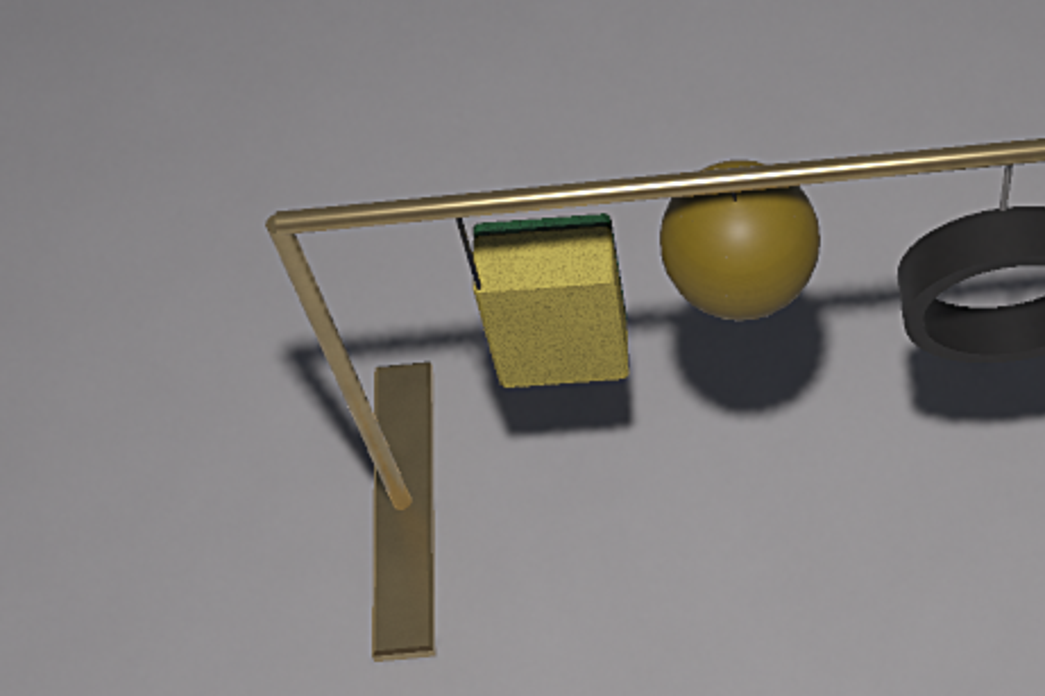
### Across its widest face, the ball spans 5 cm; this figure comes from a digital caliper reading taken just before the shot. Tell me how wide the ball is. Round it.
5 cm

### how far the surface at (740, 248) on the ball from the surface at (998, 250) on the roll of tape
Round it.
8 cm

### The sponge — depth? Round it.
66 cm

